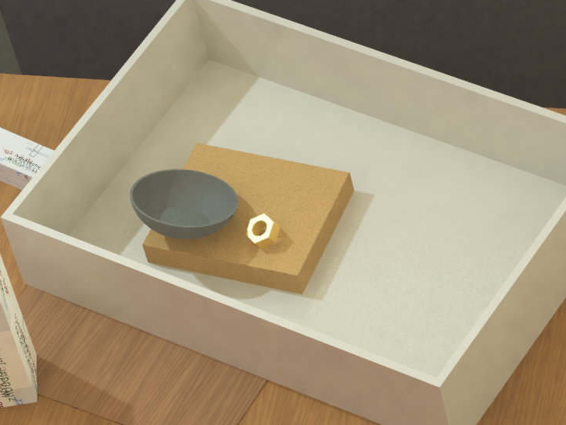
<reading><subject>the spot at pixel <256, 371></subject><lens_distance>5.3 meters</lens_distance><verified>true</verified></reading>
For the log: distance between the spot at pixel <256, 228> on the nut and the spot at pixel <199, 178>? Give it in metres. 0.12 meters
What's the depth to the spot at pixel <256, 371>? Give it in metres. 5.3 meters
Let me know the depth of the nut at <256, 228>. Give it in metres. 5.4 meters
